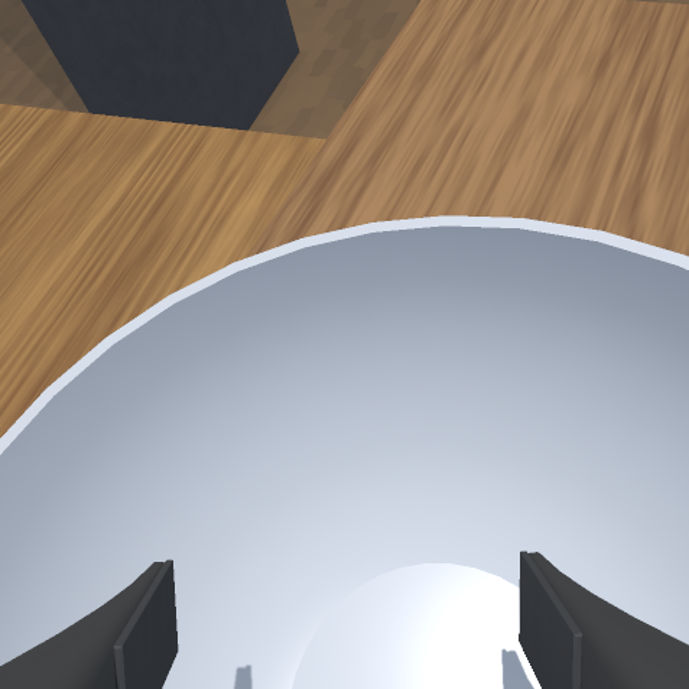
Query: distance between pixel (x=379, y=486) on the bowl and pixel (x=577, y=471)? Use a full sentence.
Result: Measured point to point, pixel (x=379, y=486) on the bowl and pixel (x=577, y=471) are 5.1 cm apart.
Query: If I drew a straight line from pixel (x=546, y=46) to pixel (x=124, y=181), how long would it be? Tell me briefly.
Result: Pixel (x=546, y=46) and pixel (x=124, y=181) are 19.6 cm apart.
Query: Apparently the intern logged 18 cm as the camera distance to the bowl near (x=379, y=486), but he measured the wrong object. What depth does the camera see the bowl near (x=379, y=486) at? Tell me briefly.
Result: The depth at the bowl near (x=379, y=486) is 17.7 cm.
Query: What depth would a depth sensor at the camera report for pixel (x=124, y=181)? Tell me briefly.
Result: The camera is separated from pixel (x=124, y=181) by 29.5 cm.
